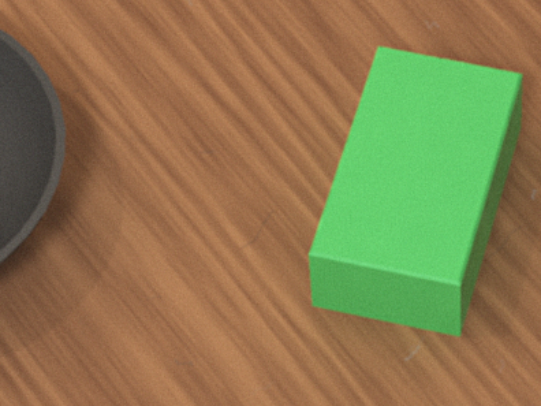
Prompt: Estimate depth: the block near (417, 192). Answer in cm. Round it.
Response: Along the camera's viewing axis, the block near (417, 192) is 94 centimeters out.

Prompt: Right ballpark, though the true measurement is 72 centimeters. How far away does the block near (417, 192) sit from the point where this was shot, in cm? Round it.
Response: The camera is separated from the block near (417, 192) by 72 centimeters.

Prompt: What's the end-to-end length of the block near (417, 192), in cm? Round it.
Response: The true length of the block near (417, 192), not its pixel size, is 7 centimeters.

